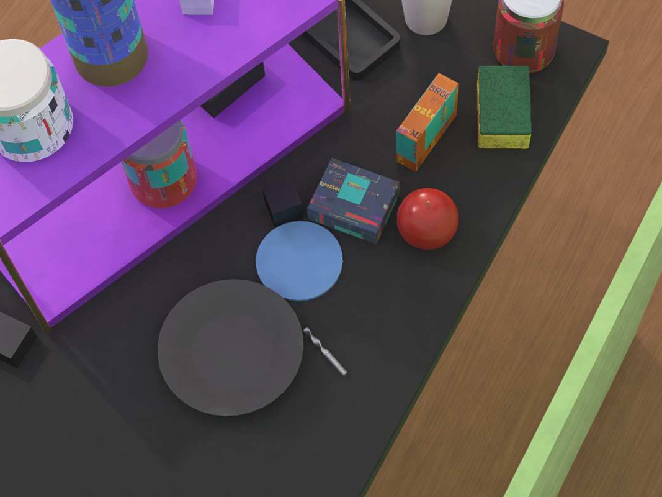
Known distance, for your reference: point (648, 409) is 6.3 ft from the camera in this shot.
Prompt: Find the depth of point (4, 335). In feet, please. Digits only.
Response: 4.2

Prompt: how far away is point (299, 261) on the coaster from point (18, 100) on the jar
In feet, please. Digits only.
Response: 1.1

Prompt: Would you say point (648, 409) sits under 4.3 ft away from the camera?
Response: No

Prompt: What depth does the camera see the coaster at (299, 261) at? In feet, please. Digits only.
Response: 4.3

